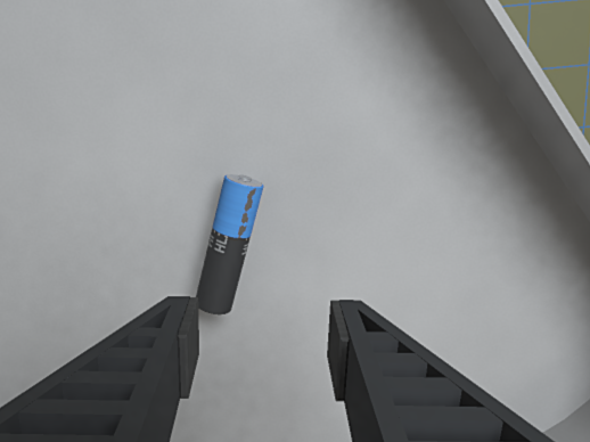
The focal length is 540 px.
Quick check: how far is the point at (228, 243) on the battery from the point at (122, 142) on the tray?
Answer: Approximately 2.1 inches.
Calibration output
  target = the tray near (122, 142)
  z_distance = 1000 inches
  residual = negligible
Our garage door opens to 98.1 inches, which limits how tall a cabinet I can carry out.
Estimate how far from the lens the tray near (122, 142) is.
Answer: It looks closer to 7.5 inches, so I'd double-check that 1000 inches.
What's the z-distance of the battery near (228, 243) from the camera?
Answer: Roughly 7.4 inches.
